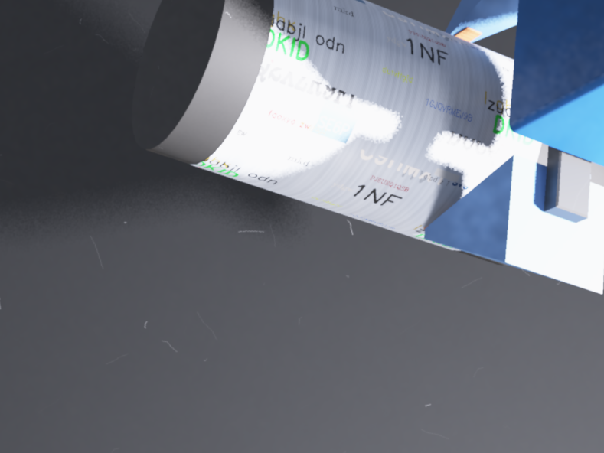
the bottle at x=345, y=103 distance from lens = 407 mm.
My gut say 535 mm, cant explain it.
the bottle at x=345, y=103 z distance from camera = 407 mm.
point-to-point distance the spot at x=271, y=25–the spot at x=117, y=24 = 401 mm.
